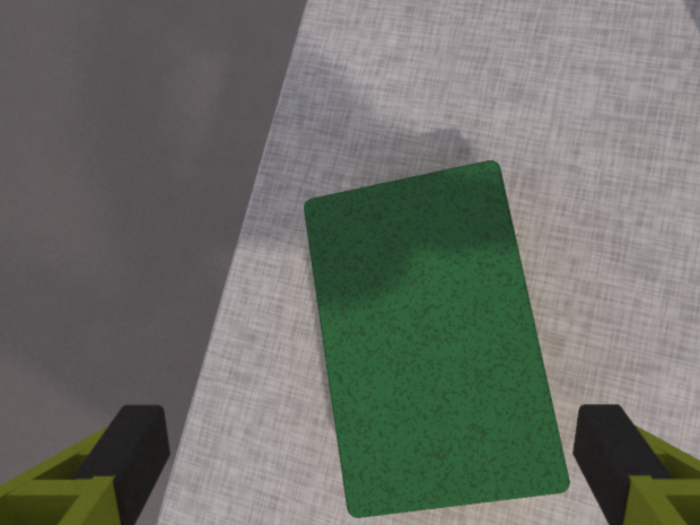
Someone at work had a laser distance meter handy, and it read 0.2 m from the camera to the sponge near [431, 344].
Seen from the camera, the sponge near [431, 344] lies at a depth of 0.2 m.
